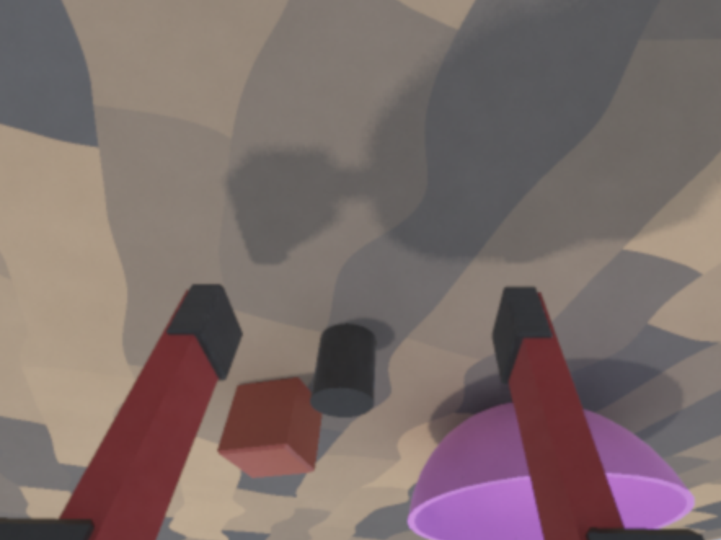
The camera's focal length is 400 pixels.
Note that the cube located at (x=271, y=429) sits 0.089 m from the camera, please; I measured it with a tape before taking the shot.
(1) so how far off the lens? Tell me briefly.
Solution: That's 0.089 m.
